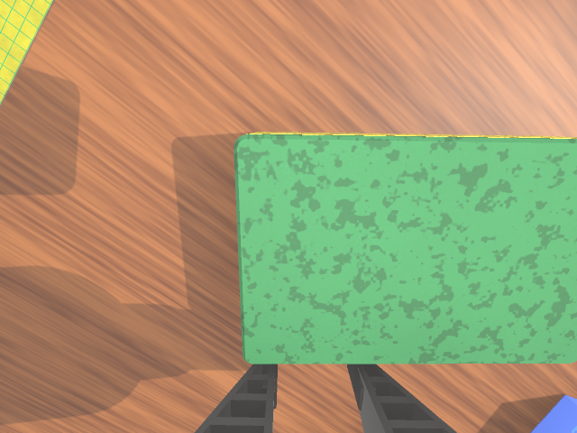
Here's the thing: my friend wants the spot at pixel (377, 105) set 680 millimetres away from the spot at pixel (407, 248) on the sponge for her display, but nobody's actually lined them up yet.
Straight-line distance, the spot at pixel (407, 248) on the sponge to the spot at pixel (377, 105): 52 millimetres.
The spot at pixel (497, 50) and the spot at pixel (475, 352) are 98 millimetres apart.
